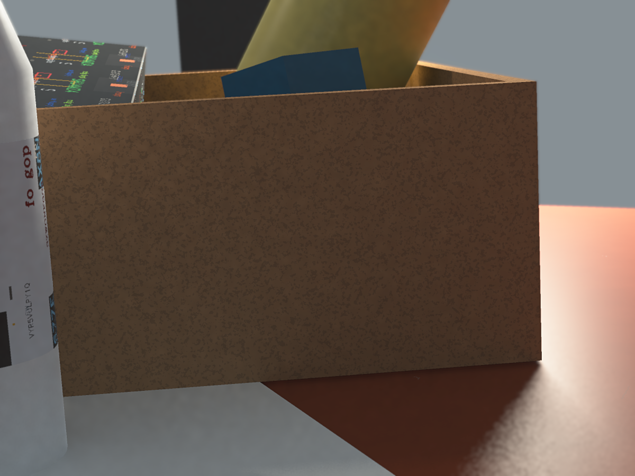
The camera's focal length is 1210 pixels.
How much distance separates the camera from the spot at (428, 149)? Around 50 centimeters
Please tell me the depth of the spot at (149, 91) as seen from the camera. Around 77.1 centimeters
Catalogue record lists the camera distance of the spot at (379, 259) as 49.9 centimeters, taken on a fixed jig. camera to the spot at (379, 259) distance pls 49.9 centimeters
